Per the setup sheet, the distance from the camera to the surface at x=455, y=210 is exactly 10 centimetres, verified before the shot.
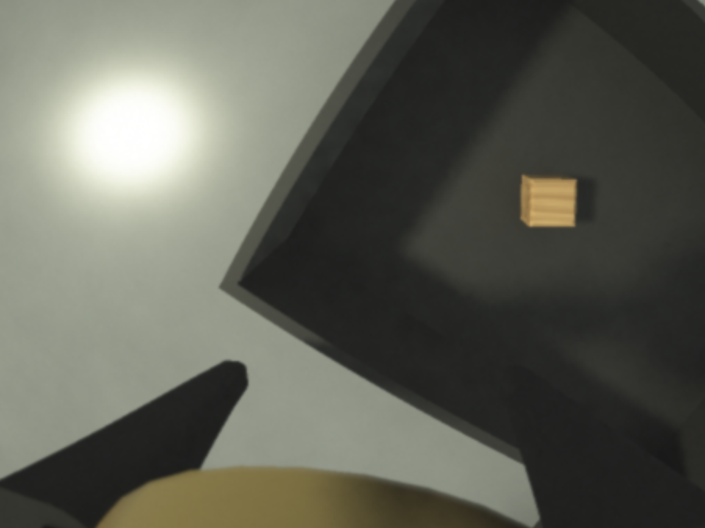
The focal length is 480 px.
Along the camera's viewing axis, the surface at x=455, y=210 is 10 centimetres out.
